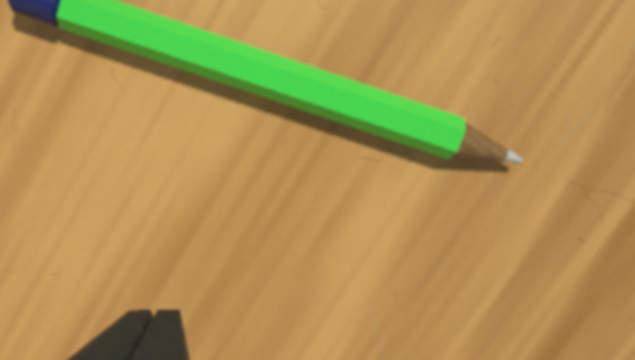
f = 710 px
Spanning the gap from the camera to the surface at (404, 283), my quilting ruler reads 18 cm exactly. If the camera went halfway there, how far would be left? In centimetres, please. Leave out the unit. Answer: 9
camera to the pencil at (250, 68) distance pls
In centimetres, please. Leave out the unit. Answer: 15.9
